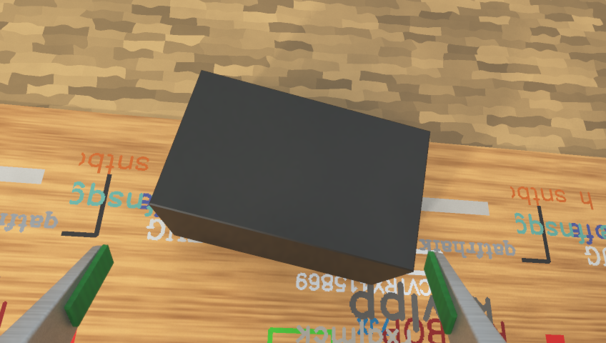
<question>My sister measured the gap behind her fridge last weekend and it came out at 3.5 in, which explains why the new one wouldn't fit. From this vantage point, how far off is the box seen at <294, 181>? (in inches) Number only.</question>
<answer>8.9</answer>
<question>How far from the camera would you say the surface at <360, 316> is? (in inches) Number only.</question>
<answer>11.1</answer>
